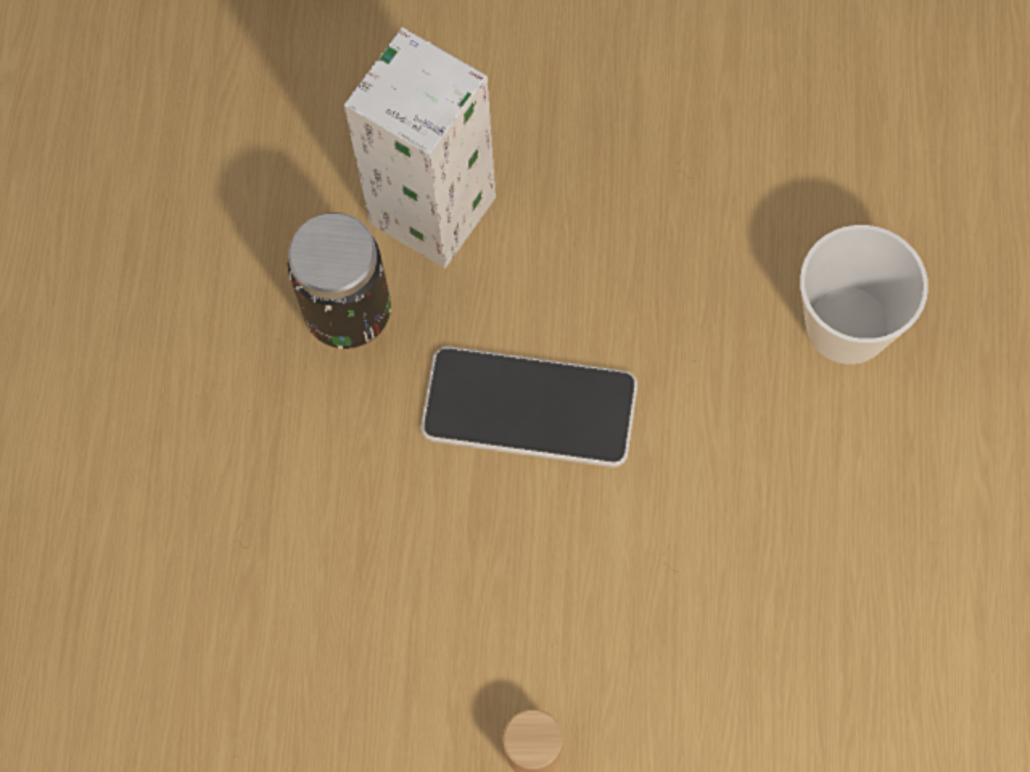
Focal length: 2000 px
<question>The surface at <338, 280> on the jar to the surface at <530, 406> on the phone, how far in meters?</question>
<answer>0.18 m</answer>
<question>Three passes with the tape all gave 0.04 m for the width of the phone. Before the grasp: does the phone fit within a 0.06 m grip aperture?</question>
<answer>yes</answer>
